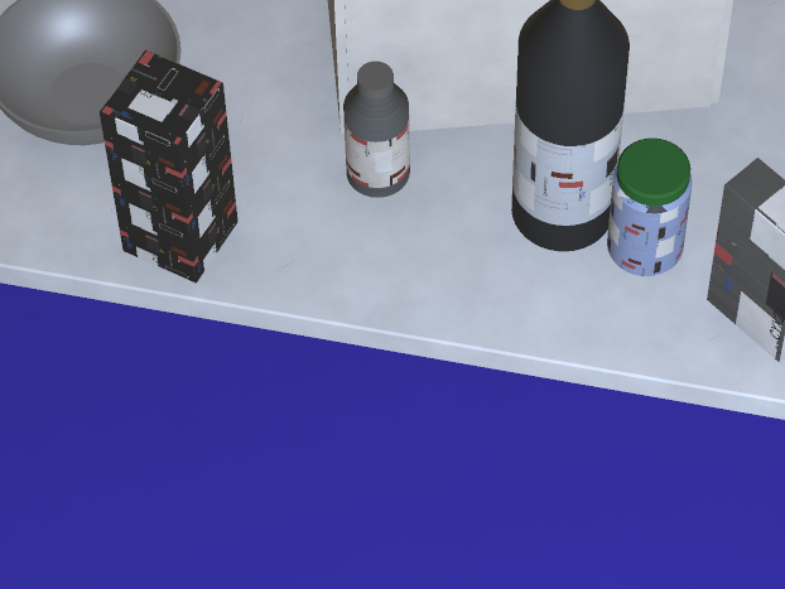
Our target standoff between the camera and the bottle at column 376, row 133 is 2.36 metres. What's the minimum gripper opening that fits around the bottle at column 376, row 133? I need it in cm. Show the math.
Depth ≈ 224.3 cm
Opposite edges: (345, 131), (408, 128)
Size in the image = √((408 - 345)² + (131 - 128)²) = 63 px
Focal length ≈ 2700 px
Physical size = depth × size in the image / focal length = 224.3 × 63 / 2700 = 5.2 cm
